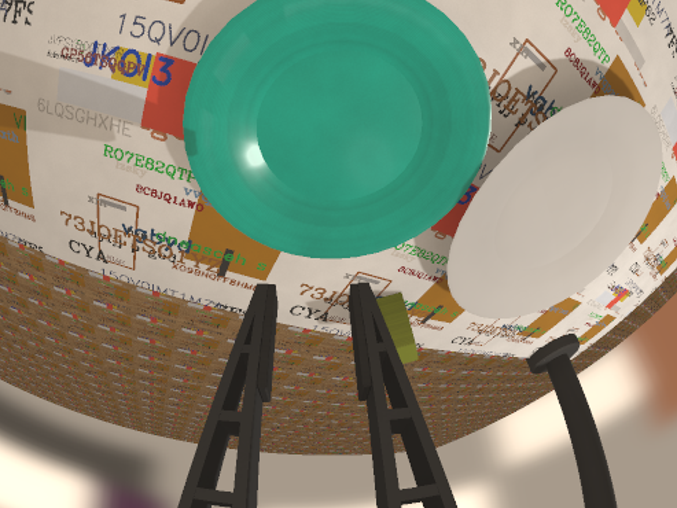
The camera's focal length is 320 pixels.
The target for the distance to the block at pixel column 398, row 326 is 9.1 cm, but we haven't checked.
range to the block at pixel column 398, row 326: 23.4 cm
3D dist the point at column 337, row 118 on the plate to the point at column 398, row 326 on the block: 15.4 cm
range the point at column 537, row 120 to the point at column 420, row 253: 12 cm
